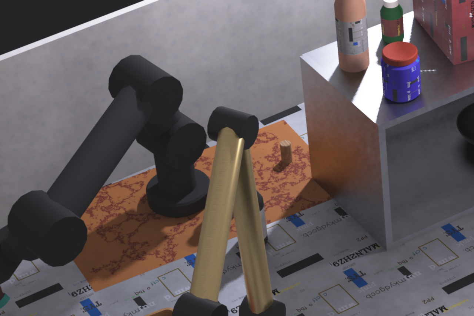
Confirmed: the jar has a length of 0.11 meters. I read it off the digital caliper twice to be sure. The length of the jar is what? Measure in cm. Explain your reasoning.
Actual span ≈ 11.0 cm (from the question)
Answer: 11.0 cm
